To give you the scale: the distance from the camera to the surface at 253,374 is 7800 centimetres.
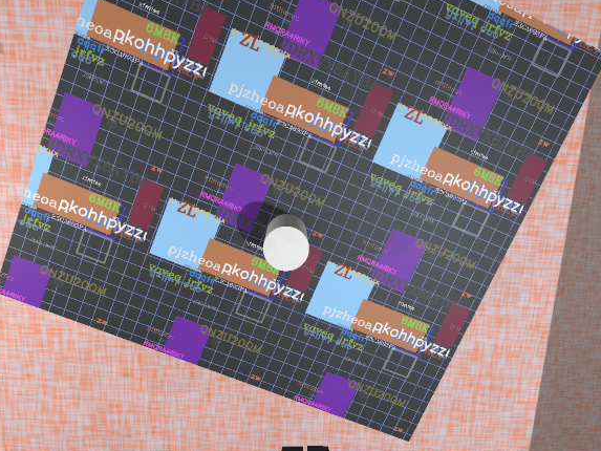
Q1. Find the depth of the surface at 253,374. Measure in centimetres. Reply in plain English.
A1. I think there's been a mix-up: it looks like 46.3 centimetres, not 7800 centimetres.

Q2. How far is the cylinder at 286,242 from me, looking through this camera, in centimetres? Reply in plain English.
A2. It's roughly 37.9 centimetres from the lens.

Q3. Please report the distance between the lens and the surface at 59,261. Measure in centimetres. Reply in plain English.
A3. Close to 43.7 centimetres.

